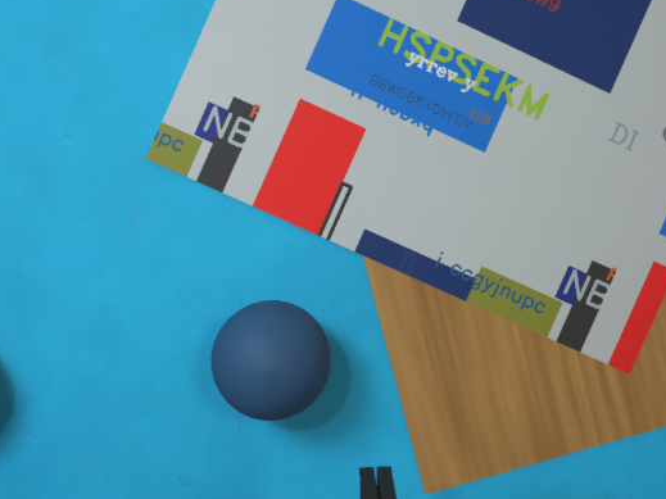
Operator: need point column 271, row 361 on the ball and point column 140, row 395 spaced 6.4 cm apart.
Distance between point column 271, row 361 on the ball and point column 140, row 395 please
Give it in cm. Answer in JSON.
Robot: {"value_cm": 7.1}
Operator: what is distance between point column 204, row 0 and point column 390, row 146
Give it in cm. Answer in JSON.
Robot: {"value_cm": 9.1}
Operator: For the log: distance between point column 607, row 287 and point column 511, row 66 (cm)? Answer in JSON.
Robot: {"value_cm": 9.7}
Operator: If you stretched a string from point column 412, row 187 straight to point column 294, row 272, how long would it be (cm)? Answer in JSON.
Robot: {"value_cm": 5.7}
